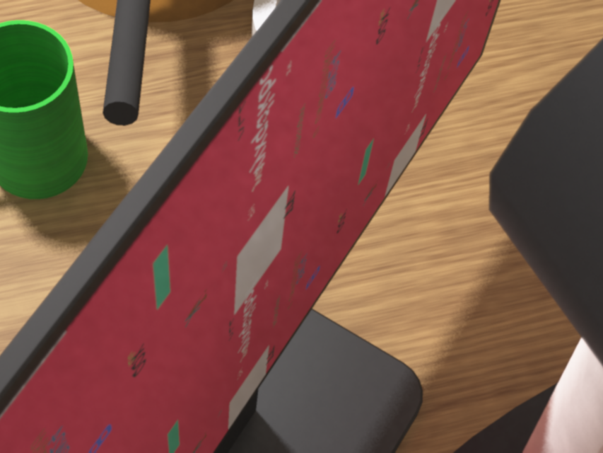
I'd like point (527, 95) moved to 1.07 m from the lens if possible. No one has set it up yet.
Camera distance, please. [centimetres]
95.5 centimeters.
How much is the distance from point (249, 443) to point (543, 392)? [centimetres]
27.4 centimeters.
